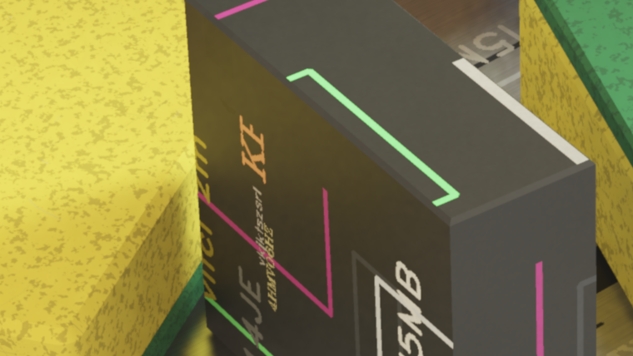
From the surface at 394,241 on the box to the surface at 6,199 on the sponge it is 8.8 cm.
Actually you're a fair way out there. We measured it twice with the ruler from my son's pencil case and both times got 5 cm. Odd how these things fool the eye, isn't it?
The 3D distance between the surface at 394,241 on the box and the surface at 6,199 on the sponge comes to 5 cm.
